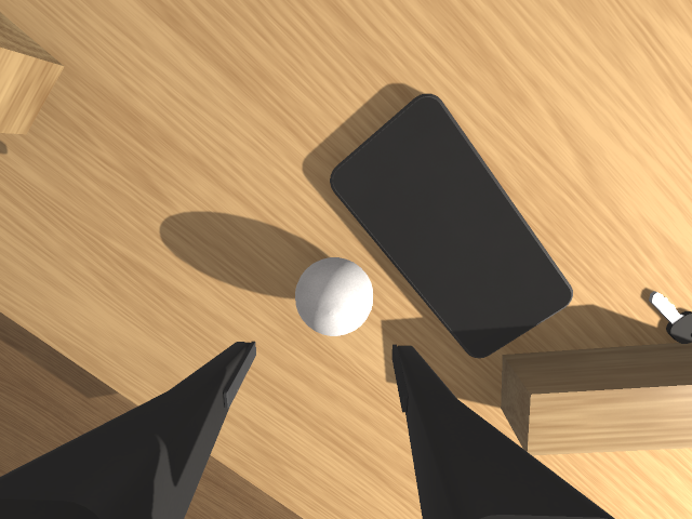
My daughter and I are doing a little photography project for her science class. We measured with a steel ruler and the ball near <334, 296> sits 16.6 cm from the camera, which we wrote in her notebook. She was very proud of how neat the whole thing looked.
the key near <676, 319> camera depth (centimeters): 20.3
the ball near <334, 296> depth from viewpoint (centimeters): 16.6
